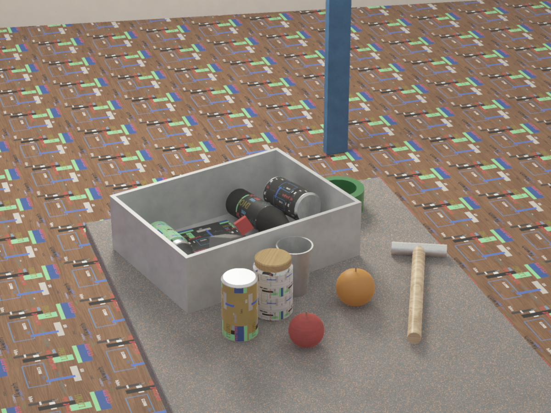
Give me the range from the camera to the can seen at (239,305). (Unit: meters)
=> 2.54
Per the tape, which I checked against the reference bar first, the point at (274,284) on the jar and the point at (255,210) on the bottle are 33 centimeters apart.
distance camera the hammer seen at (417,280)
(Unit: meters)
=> 2.72
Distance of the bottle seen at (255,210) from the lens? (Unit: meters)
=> 2.9
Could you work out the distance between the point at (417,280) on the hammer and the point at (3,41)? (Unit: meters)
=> 3.46
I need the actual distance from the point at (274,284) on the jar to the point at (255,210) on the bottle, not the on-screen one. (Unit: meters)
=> 0.33
